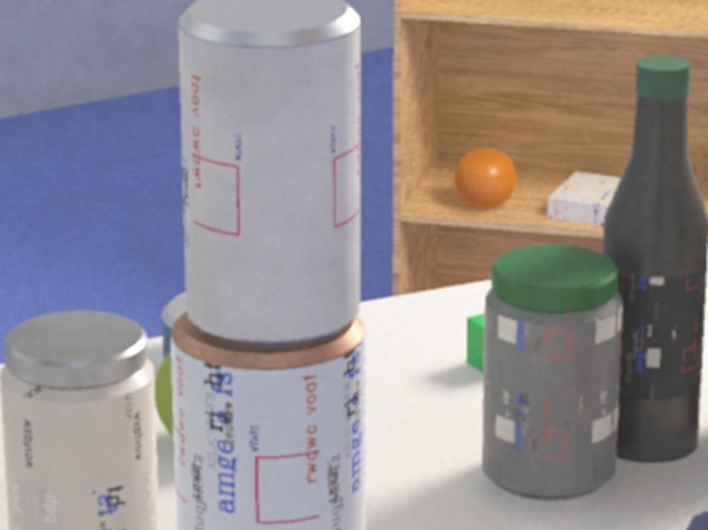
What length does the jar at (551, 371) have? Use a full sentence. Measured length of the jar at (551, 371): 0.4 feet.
The overall length of the jar at (551, 371) works out to 0.4 feet.
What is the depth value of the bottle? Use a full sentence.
The depth at the bottle is 4.6 feet.
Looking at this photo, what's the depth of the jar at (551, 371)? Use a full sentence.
Measured from the camera, the jar at (551, 371) is 4.5 feet away.
